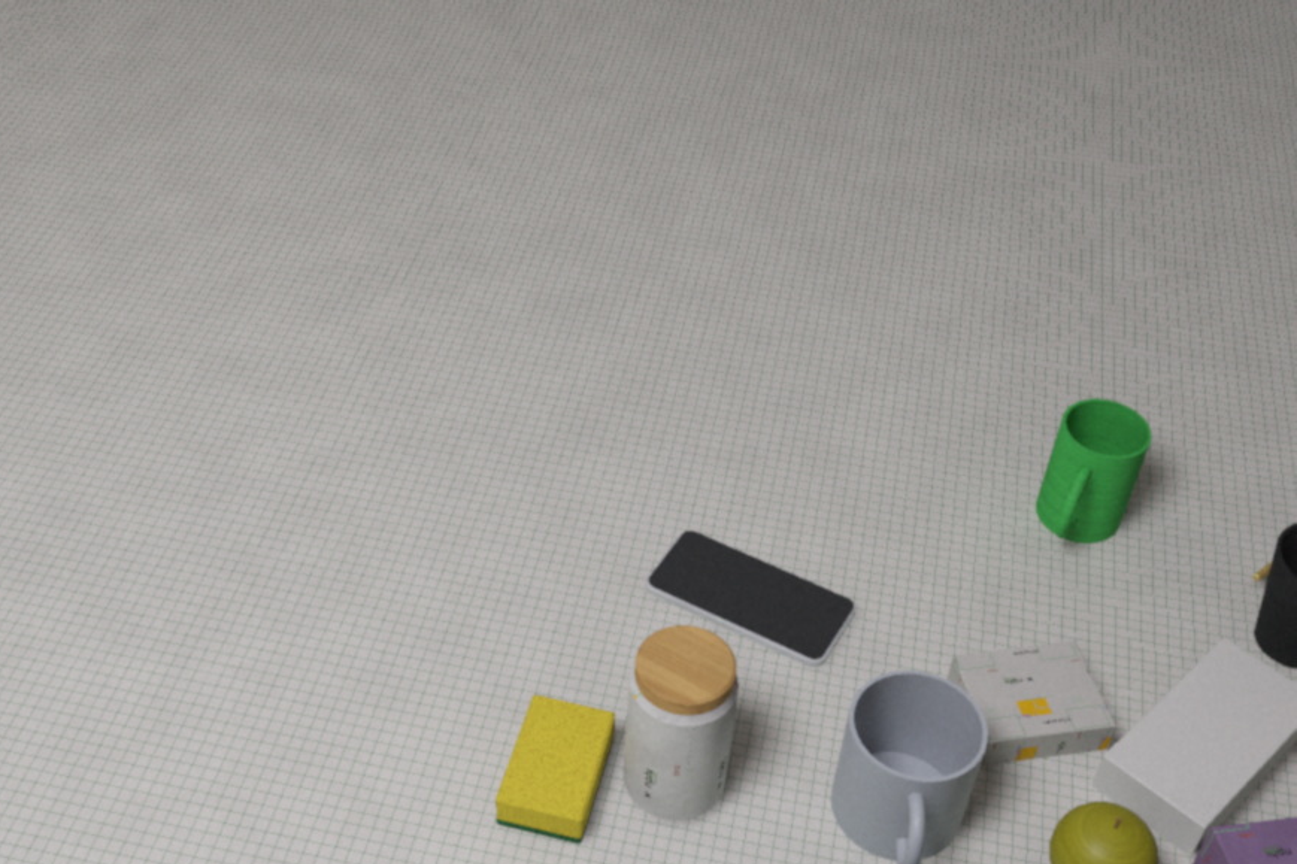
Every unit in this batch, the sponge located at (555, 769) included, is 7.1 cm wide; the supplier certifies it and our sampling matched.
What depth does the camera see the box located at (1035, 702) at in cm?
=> about 132.5 cm
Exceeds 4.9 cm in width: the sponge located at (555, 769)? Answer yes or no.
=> yes
